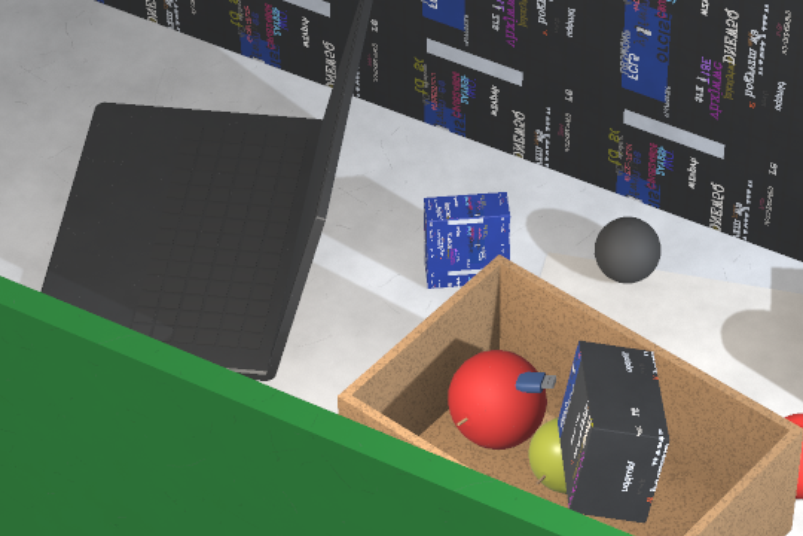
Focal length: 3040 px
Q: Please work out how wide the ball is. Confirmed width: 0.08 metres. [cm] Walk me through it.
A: True span ~ 8.0 cm (given)
There's nothing to calculate: the width is 8.0 cm.
